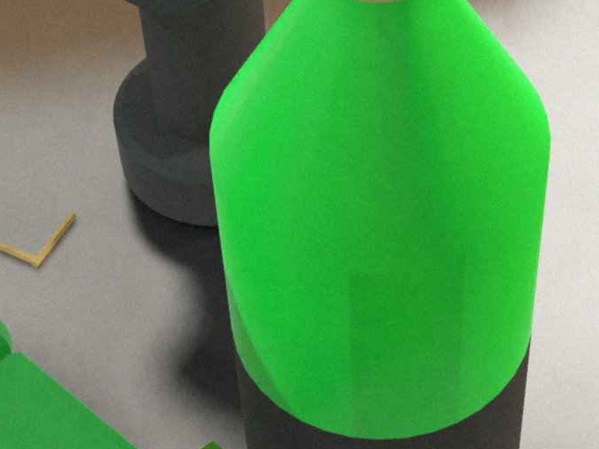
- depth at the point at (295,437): 50.8 centimeters
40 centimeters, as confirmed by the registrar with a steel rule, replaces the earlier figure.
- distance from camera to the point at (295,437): 40 centimeters
